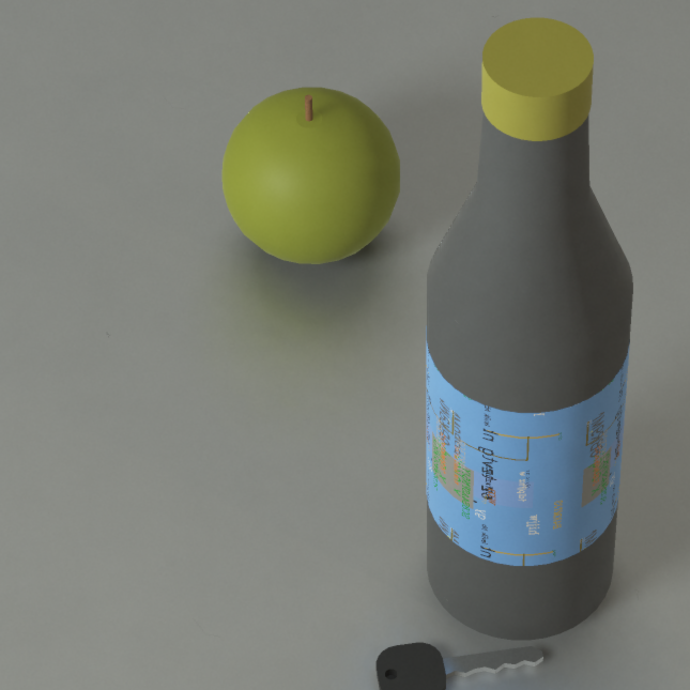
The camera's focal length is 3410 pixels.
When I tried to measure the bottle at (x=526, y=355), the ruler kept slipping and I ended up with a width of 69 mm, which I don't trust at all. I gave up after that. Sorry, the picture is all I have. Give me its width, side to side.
59 mm wide.
